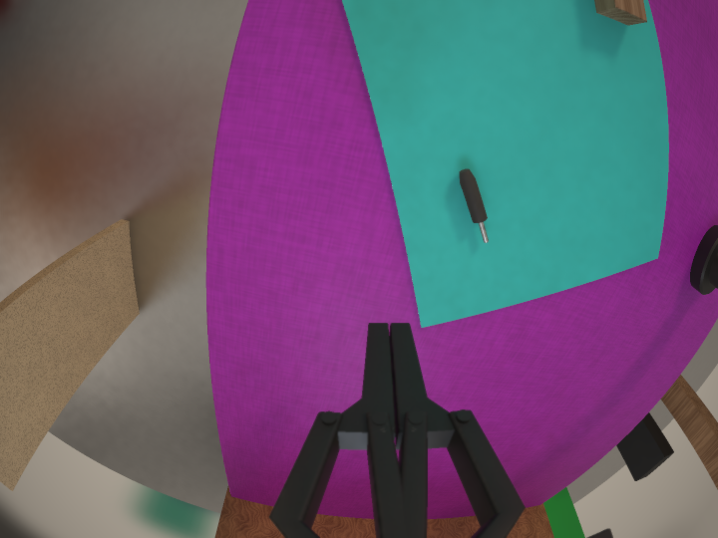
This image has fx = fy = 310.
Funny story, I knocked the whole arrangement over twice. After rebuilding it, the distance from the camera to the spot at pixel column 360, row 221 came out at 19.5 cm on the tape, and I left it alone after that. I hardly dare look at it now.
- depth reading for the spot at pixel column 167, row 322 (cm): 123.3
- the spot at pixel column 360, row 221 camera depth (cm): 19.5
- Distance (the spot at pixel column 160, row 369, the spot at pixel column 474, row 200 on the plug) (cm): 178
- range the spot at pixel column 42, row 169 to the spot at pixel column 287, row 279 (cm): 168
